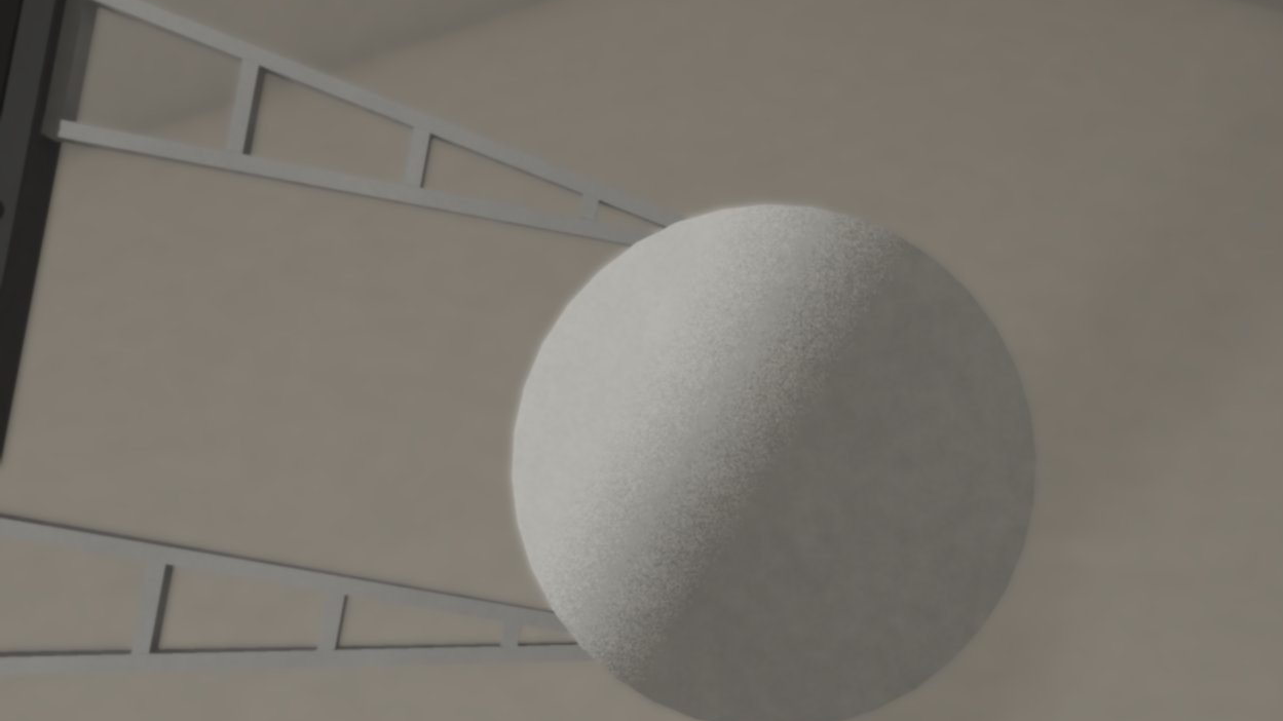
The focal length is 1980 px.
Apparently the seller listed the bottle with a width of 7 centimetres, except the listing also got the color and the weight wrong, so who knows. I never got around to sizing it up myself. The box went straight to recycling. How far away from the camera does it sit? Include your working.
Actual span ≈ 6.0 cm
Endpoints: (539, 584), (1007, 350)
Span in pixels = sqrt((1007 - 539)^2 + (584 - 350)^2) = 523 px
Depth = focal length * actual span / span in pixels = 1980 * 6.0 / 523 = 22.7 cm
